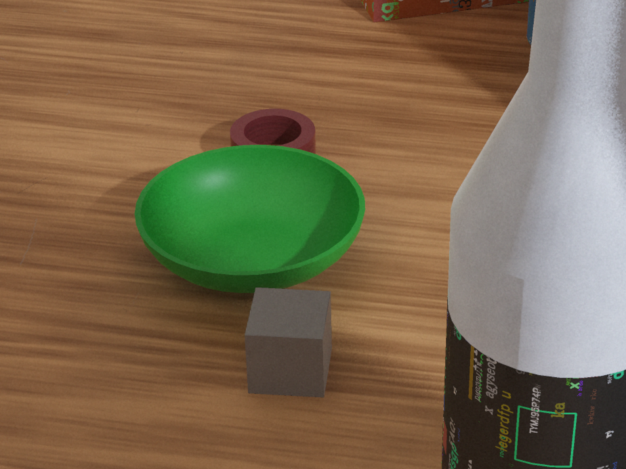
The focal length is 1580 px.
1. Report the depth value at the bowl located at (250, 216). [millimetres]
Roughly 829 mm.
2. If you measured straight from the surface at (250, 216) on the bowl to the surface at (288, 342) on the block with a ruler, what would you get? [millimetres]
Roughly 143 mm.
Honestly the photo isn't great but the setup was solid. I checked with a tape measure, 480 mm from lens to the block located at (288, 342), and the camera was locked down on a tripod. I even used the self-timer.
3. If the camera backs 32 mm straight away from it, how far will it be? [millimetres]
512 mm.
